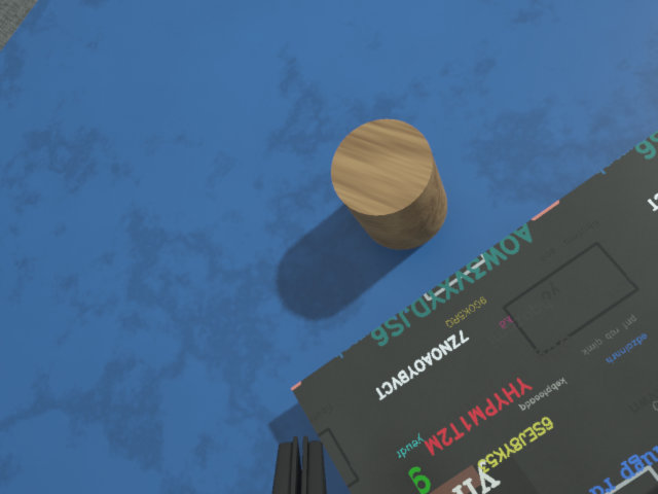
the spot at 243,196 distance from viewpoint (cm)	22
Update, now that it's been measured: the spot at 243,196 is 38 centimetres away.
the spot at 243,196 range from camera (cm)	38
